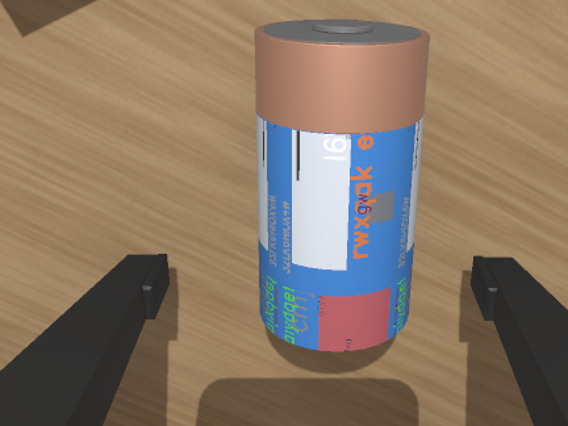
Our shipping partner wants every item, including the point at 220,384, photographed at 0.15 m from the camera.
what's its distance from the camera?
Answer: 0.176 m
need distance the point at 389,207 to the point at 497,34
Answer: 0.048 m
